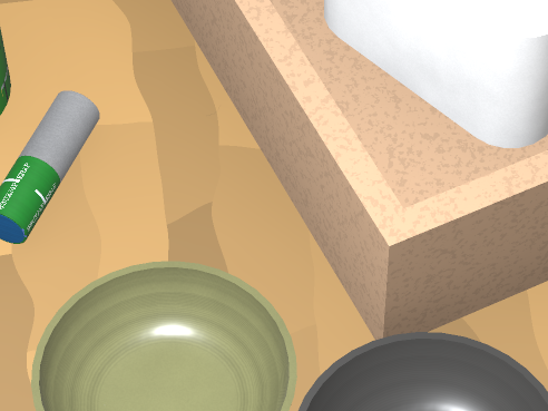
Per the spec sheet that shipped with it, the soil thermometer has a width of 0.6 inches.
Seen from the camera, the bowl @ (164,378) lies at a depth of 29.6 inches.
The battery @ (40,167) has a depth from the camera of 31.2 inches.
